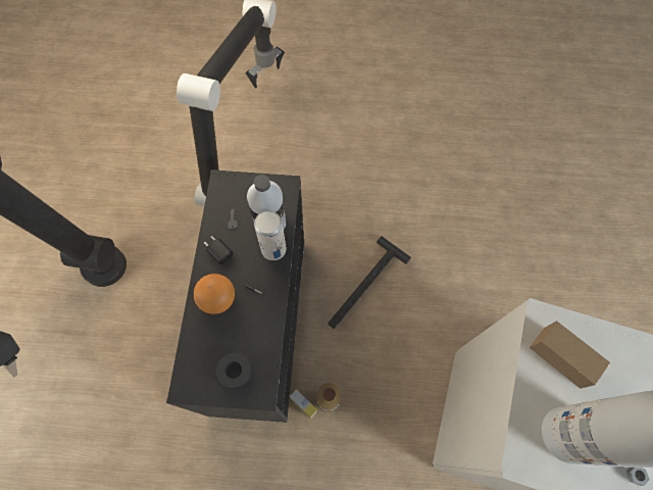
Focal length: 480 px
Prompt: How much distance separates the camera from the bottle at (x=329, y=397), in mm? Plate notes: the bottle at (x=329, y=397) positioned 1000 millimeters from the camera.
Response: 1000 millimeters

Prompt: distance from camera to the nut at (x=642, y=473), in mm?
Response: 661 millimeters

